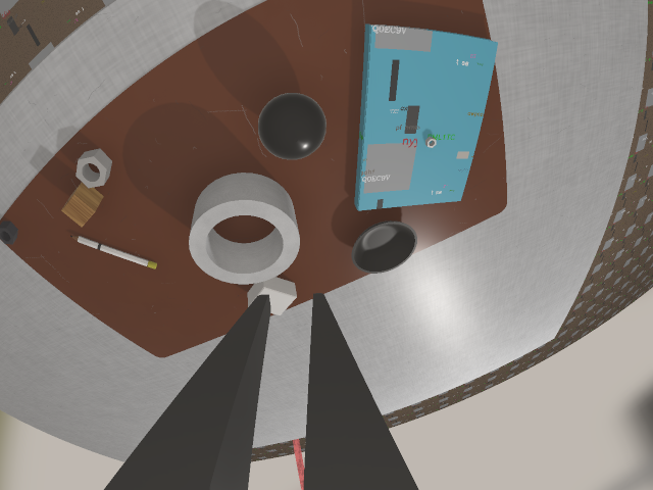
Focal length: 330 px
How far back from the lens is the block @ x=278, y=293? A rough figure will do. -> Approximately 40 centimeters
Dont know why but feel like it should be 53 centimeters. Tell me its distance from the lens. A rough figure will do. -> Approximately 40 centimeters
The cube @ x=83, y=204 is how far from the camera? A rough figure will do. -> Approximately 26 centimeters
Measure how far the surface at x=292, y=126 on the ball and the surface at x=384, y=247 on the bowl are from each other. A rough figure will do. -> Approximately 23 centimeters
